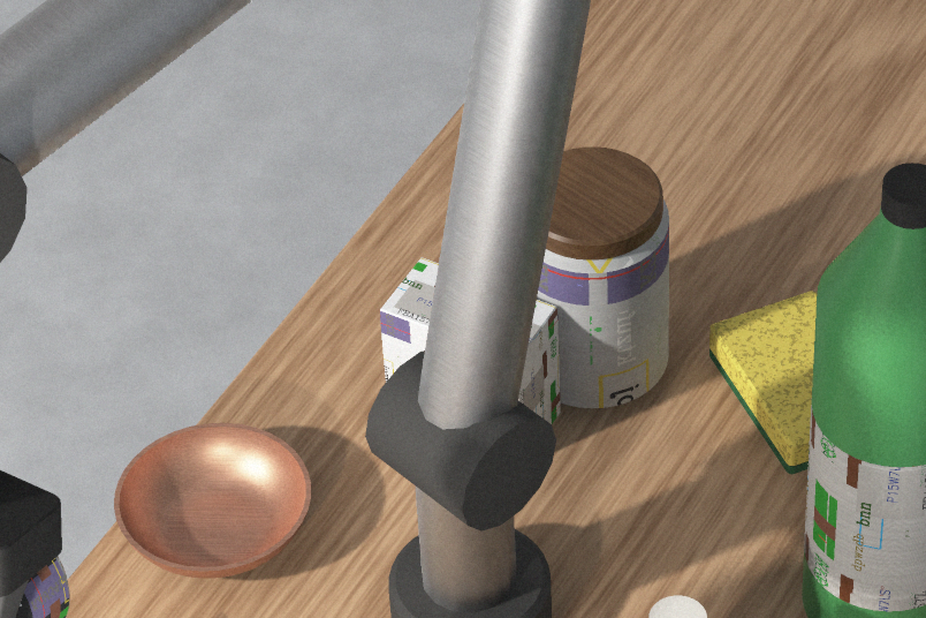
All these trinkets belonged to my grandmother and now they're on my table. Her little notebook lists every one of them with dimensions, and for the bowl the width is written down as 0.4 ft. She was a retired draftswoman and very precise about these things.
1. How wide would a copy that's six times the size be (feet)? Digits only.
2.4
